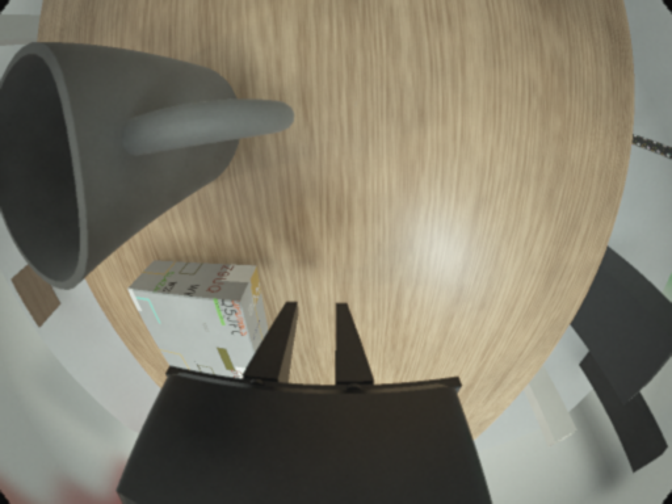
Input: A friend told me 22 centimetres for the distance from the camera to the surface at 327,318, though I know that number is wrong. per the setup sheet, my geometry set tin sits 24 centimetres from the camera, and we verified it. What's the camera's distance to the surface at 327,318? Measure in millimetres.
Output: approximately 182 millimetres
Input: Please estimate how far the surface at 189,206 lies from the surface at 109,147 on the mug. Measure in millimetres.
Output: approximately 109 millimetres
